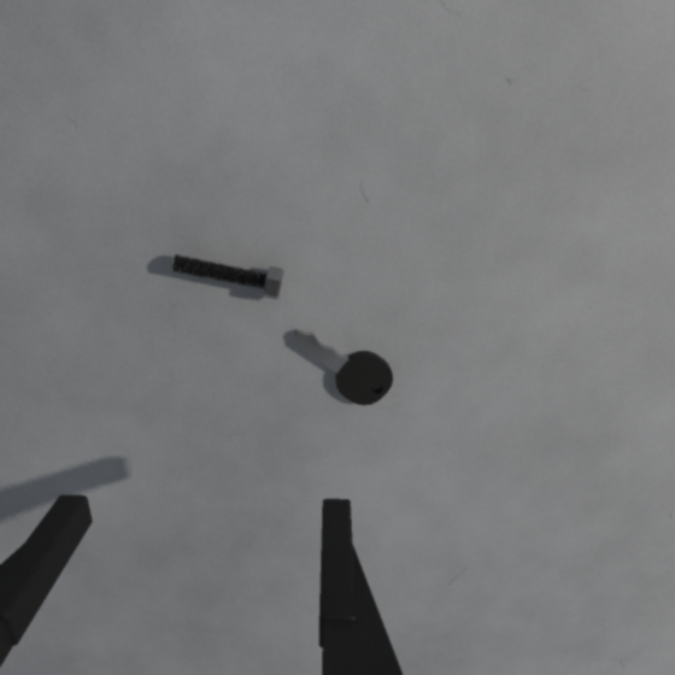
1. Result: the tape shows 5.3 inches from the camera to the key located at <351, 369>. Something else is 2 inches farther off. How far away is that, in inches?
7.3 inches
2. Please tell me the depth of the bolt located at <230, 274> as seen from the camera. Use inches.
4.7 inches
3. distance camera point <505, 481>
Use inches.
6.1 inches
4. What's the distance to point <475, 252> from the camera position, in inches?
4.9 inches
